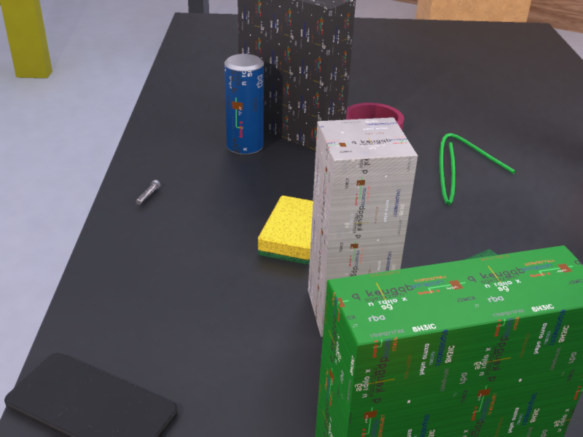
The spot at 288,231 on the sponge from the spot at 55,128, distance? Roughly 2.097 m in a straight line.
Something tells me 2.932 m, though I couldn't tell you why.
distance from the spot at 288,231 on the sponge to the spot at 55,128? 2.097 m or so.
